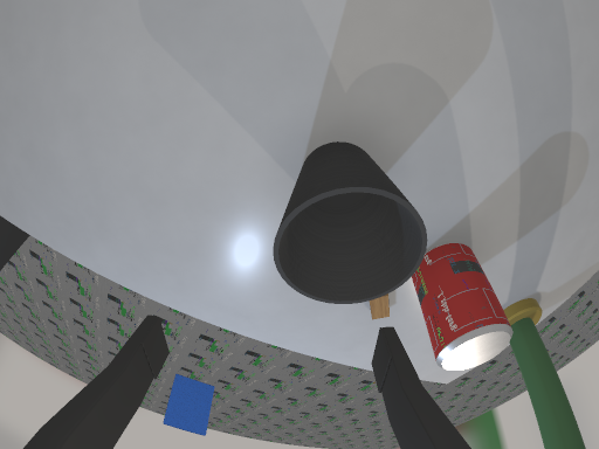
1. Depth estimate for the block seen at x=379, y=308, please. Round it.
32 cm.
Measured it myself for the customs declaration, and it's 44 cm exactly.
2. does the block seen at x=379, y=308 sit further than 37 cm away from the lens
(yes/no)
Yes.
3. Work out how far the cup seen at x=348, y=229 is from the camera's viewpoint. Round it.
32 cm.
